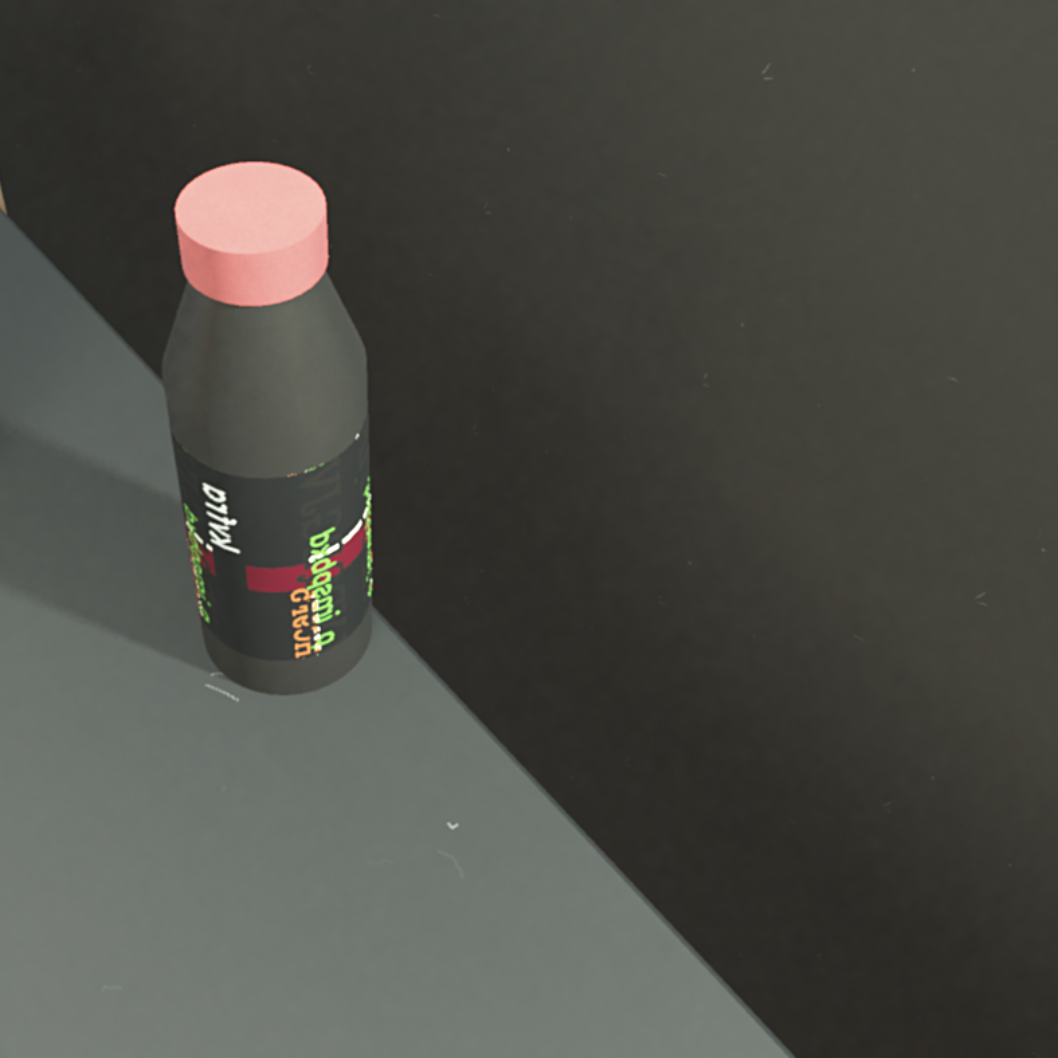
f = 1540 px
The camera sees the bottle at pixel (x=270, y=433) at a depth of 32.5 cm.
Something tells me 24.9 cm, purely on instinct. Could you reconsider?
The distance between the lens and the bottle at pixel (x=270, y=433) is 32.5 cm.
